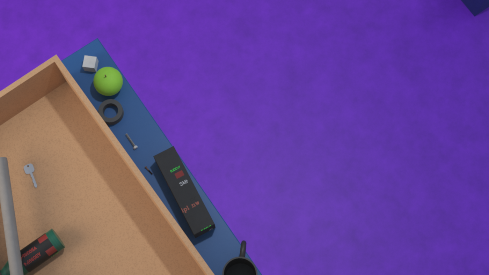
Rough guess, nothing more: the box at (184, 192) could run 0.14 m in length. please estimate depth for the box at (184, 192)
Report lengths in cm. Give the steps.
True size ~ 18.6 cm
Edge pixels: (163, 151), (205, 232)
Size in the image = sqrt((205 - 163)**2 + (232 - 151)**2) = 91 px
Focal length ~ 870 px
Depth = focal length * true size / size in the image = 870 * 18.6 / 91 = 177.8 cm
